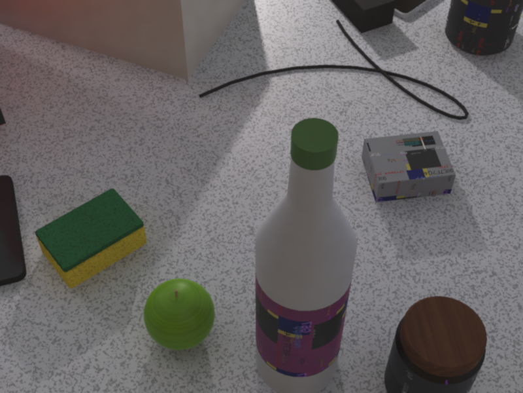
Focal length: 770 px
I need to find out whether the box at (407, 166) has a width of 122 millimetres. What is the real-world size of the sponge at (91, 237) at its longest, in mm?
It's 96 millimetres long.
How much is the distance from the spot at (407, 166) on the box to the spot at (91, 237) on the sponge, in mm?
Around 339 millimetres, point to point.
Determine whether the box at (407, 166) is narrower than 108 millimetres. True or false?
True.
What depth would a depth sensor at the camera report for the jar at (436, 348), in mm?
It's about 619 millimetres away.
